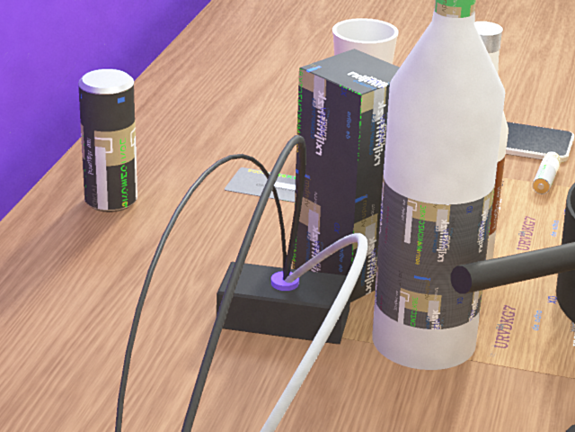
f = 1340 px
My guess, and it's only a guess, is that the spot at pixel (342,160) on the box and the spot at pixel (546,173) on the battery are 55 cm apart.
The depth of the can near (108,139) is 128 cm.
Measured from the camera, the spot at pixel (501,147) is 118 cm away.
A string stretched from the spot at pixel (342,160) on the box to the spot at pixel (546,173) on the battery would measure 33 cm.
